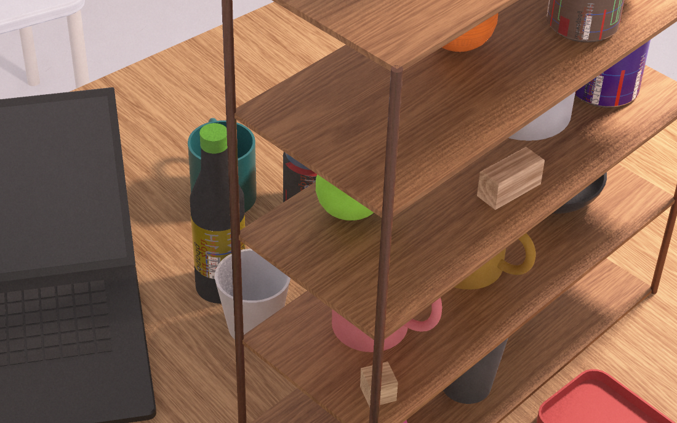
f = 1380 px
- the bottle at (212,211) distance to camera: 1.5 meters.
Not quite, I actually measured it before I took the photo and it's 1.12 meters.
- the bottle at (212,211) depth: 1.12 meters.
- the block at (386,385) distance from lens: 0.96 meters.
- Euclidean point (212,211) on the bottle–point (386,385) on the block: 0.24 meters.
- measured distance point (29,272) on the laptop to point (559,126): 0.48 meters.
